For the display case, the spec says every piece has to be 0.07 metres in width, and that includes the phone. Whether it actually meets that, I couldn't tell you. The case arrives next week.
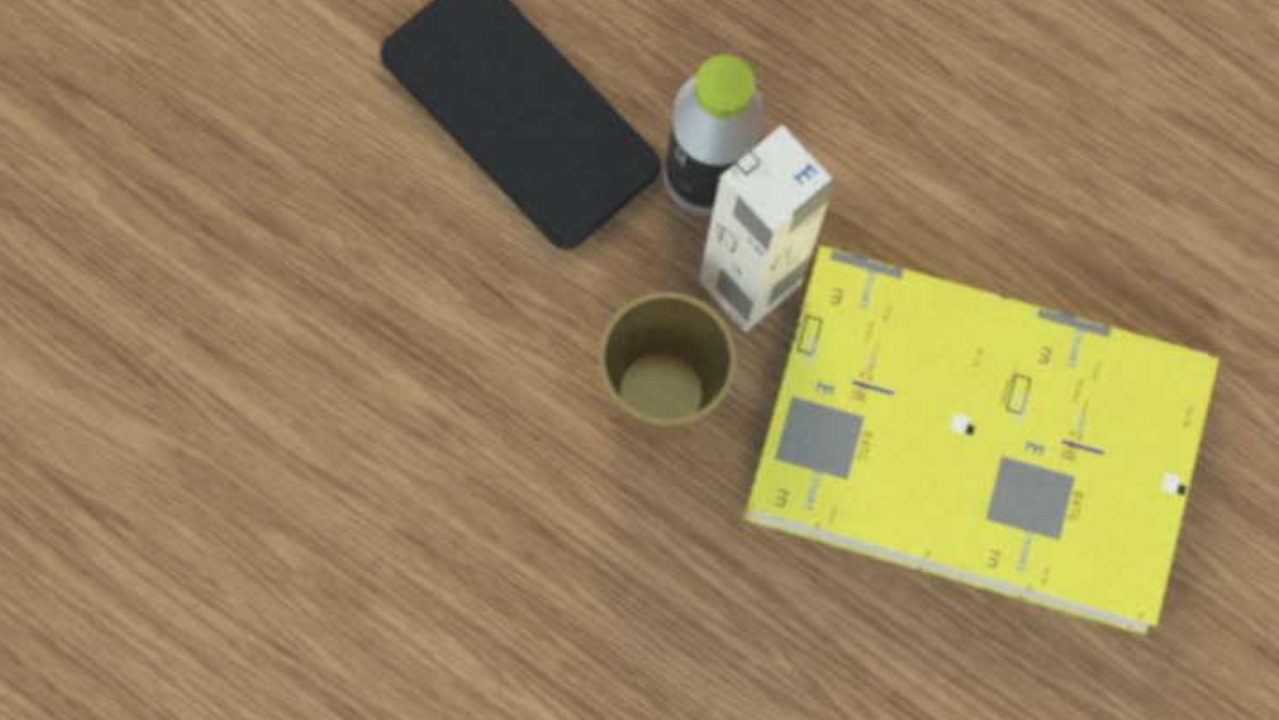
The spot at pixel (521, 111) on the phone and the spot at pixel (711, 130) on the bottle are 0.16 metres apart.
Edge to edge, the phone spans 0.08 metres.
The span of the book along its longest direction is 0.22 metres.
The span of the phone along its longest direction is 0.16 metres.
